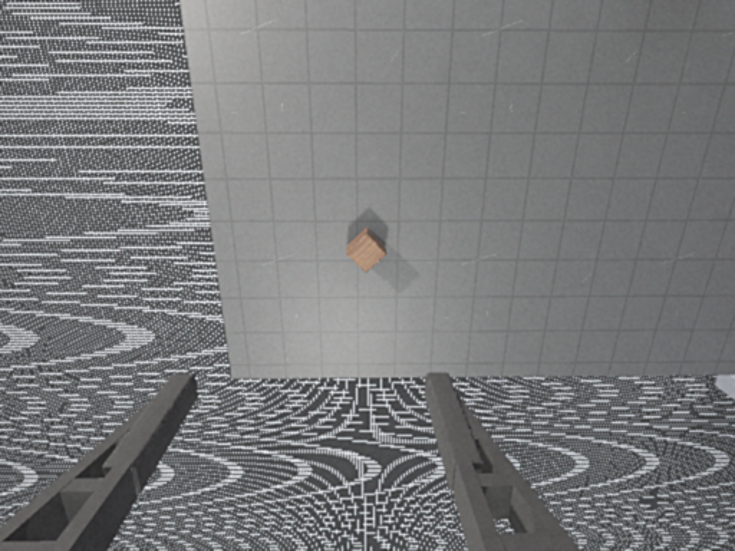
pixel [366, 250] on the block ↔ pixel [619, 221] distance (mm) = 250
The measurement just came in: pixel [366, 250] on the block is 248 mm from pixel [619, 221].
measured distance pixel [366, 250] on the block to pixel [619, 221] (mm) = 248
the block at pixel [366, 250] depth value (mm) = 373
